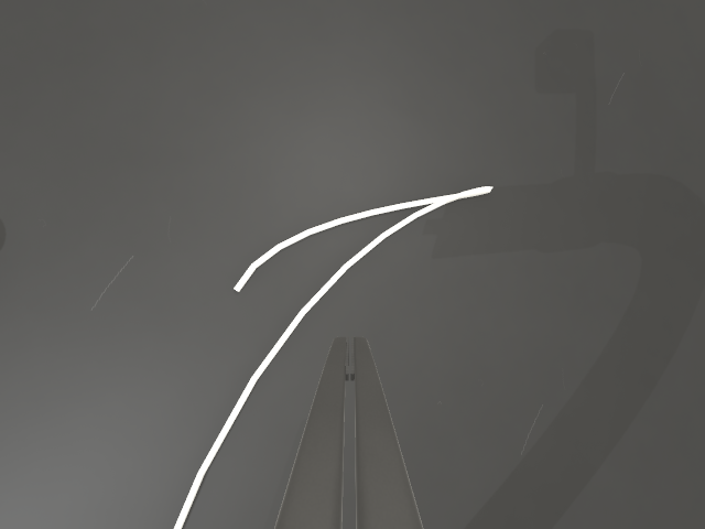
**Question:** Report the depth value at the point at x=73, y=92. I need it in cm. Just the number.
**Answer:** 22

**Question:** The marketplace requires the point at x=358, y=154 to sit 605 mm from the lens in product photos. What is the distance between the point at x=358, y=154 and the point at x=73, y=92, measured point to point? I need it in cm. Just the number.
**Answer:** 22.2

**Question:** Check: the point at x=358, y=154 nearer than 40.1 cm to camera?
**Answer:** Yes

